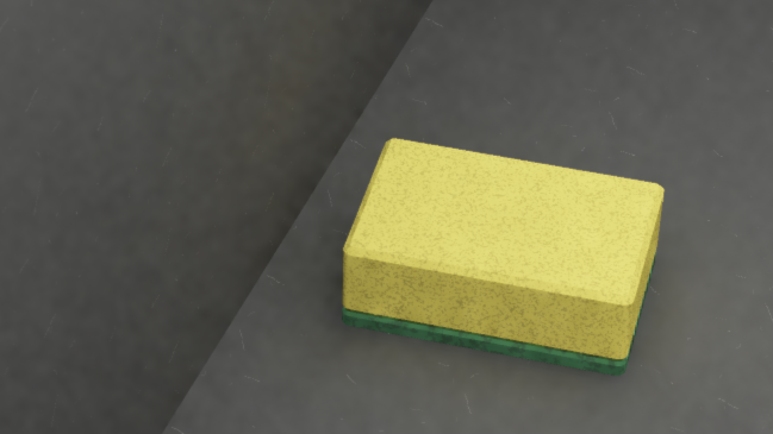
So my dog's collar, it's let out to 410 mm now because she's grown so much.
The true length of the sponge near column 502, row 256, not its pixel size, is 93 mm.
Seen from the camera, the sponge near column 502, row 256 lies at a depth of 835 mm.
